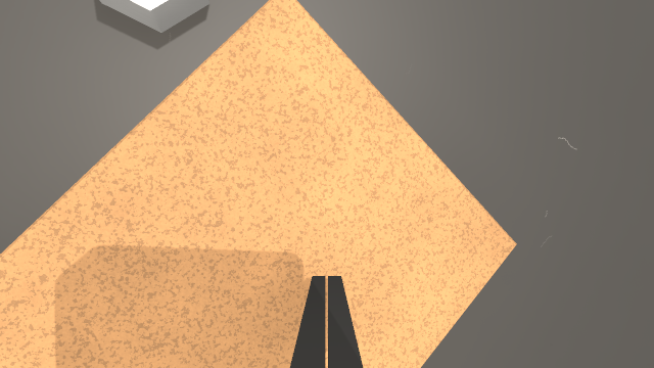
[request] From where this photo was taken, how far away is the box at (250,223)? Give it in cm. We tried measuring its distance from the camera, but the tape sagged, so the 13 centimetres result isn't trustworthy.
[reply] 12.1 centimetres
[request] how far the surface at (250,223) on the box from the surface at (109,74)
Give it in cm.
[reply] 8 centimetres
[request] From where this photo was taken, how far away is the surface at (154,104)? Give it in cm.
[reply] 13.9 centimetres
